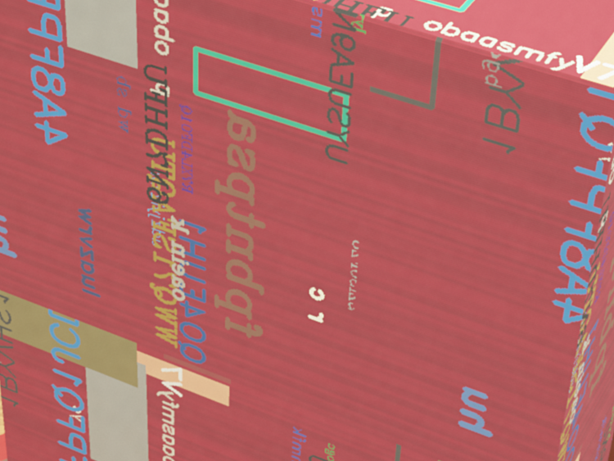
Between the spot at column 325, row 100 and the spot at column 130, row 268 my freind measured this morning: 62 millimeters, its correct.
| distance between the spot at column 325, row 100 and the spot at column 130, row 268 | 62 millimeters |
